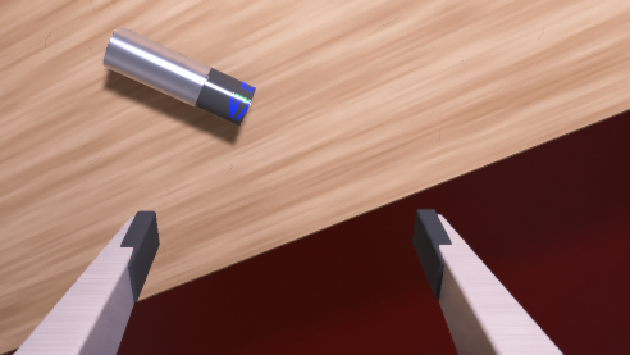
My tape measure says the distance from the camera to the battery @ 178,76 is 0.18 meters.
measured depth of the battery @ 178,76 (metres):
0.18
